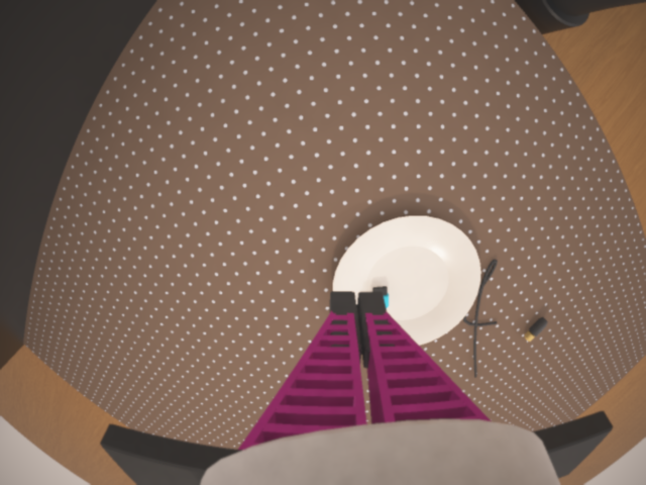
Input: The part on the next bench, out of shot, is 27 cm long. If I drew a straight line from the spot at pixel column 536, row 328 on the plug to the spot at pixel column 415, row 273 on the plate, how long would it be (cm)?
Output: That's roughly 23.6 cm.
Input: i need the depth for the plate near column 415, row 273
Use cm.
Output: The camera is 40 cm from the plate near column 415, row 273.
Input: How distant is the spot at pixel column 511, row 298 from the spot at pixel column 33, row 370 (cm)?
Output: Close to 278.3 cm.
